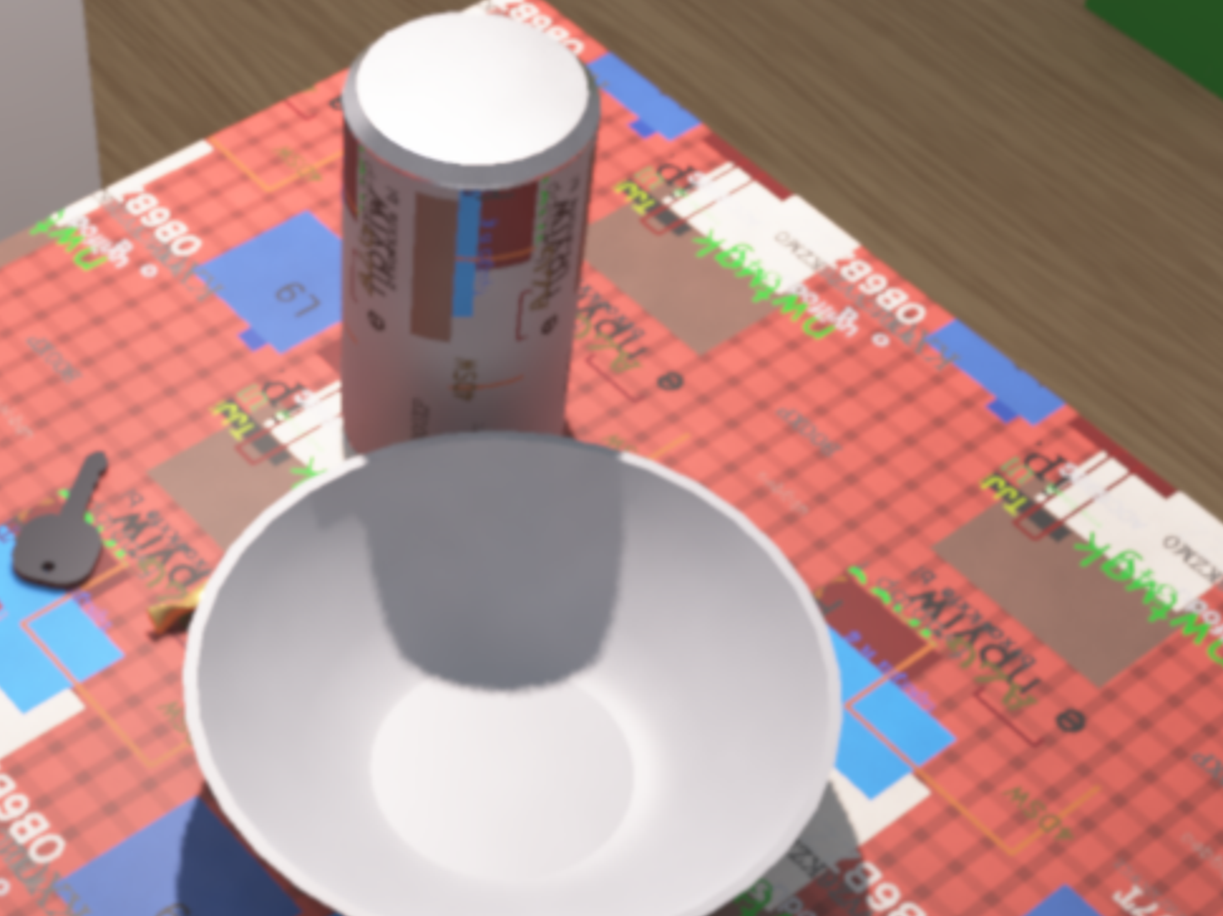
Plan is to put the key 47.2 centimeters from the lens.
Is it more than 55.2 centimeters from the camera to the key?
Yep
